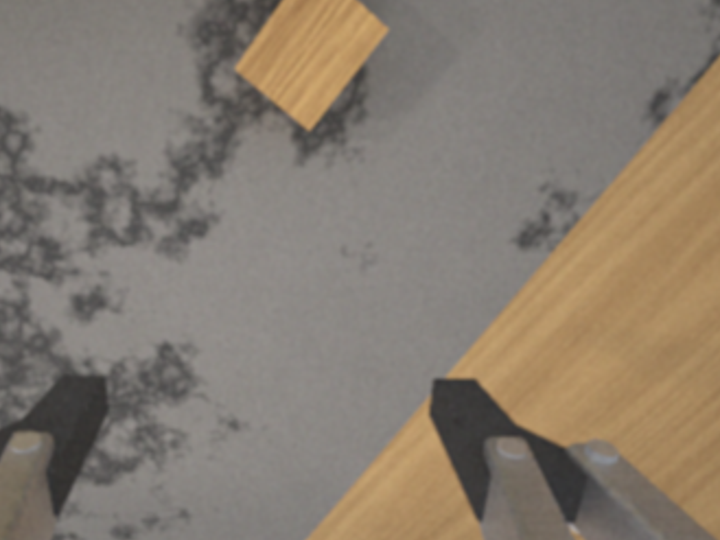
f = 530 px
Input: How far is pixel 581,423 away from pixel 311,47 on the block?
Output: 8.7 inches.
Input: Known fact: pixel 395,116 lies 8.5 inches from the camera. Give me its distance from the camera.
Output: 8.5 inches.
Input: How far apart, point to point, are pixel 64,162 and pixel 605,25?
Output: 8.4 inches.
